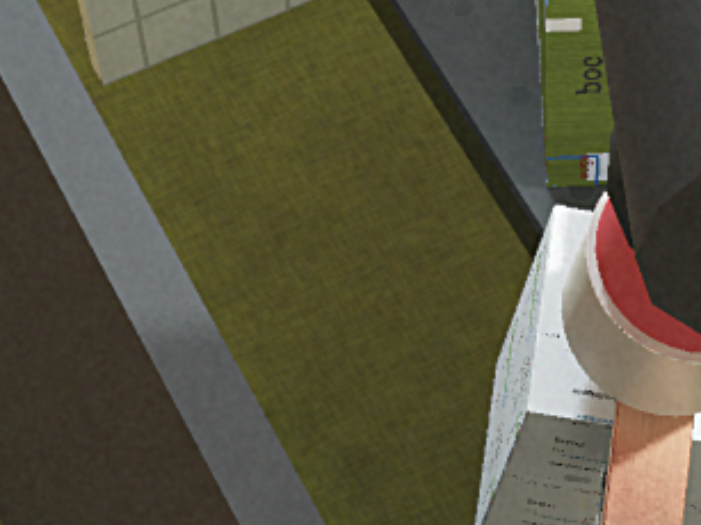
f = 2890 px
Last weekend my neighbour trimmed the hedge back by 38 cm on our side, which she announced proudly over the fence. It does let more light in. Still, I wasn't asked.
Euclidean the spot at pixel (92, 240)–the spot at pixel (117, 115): 113 cm
